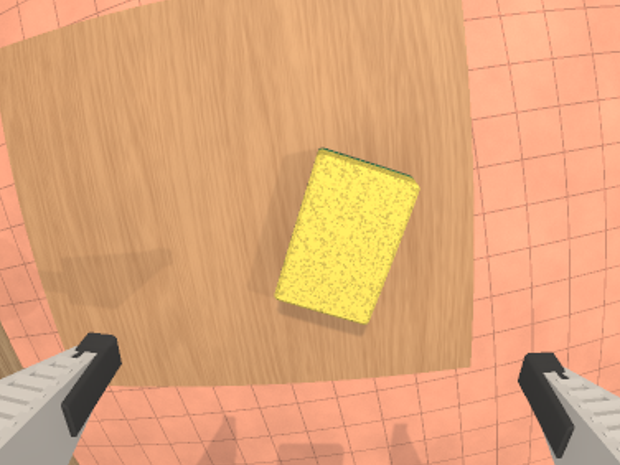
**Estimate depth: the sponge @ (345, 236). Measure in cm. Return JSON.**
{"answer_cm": 26.6}

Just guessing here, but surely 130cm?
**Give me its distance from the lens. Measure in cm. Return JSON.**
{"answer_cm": 26.6}

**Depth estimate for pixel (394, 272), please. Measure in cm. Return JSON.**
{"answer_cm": 30}

